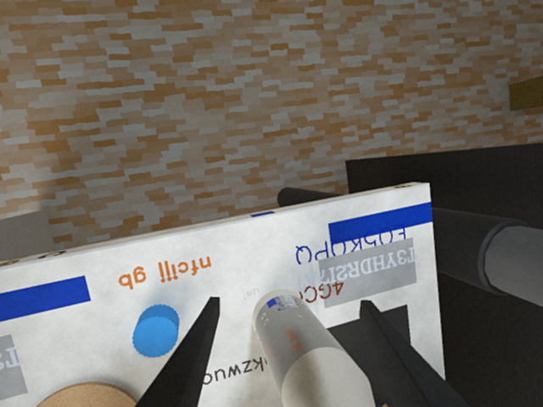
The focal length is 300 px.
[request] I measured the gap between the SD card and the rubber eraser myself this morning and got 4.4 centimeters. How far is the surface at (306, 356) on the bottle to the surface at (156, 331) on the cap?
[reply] Just about 13.1 centimeters.
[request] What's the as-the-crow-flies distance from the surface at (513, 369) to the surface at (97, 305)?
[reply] Around 83.3 centimeters.
